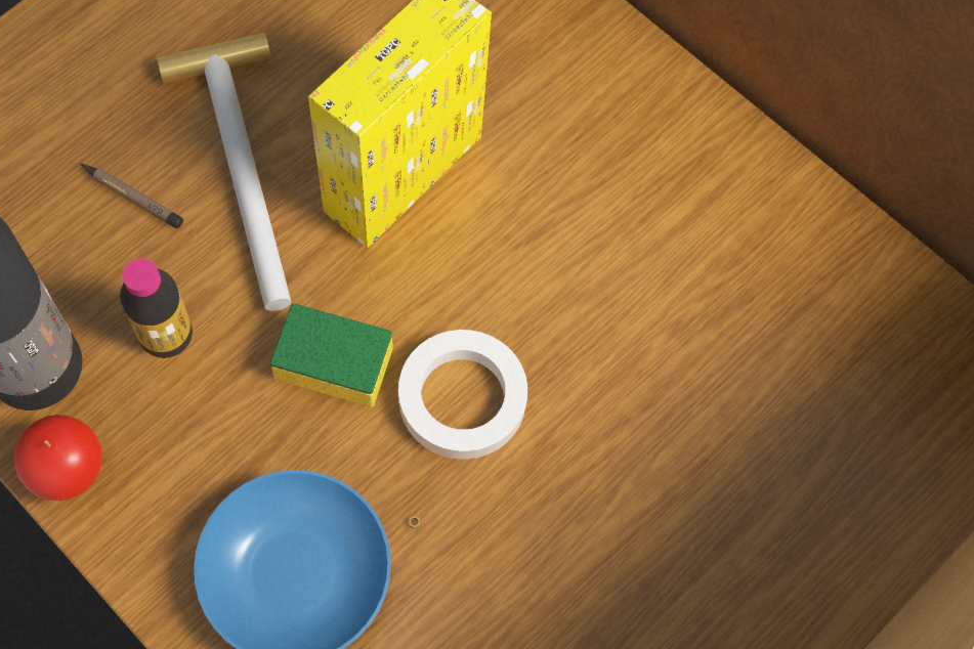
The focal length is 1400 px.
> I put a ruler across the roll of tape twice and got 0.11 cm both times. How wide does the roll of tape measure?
That 0.11 cm doesn't fit this picture. I'd estimate 0.114 m.
